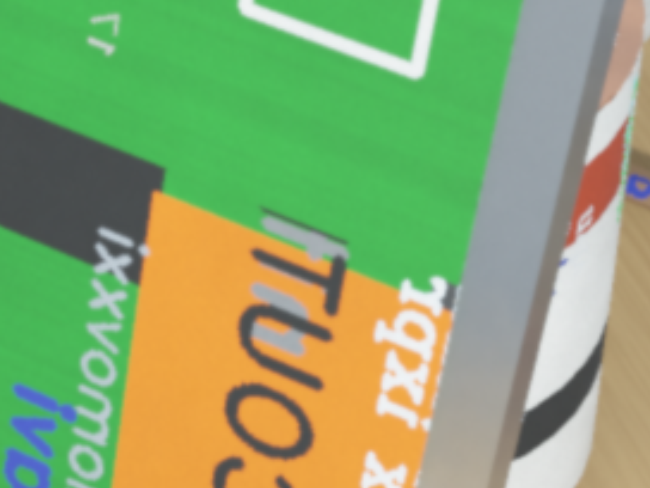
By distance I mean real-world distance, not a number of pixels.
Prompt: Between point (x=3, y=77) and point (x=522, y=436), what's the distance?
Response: ~5.1in.

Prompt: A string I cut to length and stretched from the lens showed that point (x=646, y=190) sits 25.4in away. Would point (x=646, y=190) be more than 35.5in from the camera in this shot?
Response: No.

